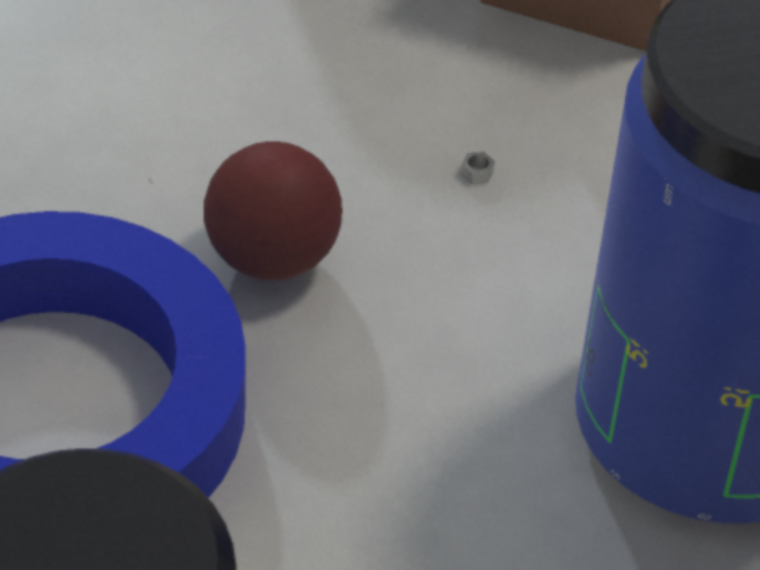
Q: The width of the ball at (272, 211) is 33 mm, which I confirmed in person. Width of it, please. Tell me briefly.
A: The ball at (272, 211) has a width of 33 mm.
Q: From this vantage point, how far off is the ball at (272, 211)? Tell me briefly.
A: The distance between the lens and the ball at (272, 211) is 521 mm.
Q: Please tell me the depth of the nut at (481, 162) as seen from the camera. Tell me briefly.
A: The camera sees the nut at (481, 162) at a depth of 573 mm.
